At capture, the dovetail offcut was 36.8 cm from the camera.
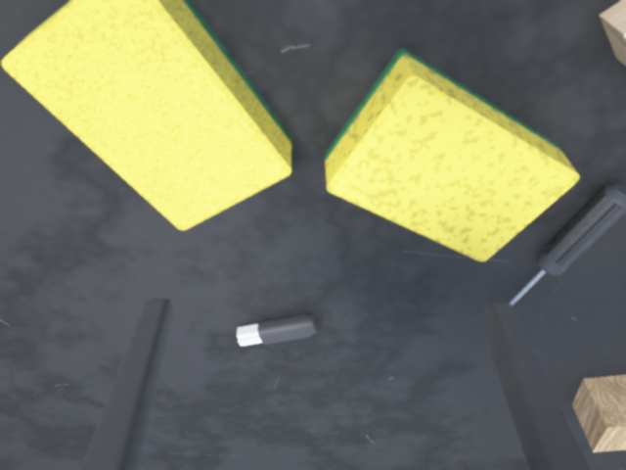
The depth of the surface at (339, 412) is 41.8 cm.
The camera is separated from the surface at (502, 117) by 21.9 cm.
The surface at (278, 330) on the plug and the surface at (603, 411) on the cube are 25.2 cm apart.
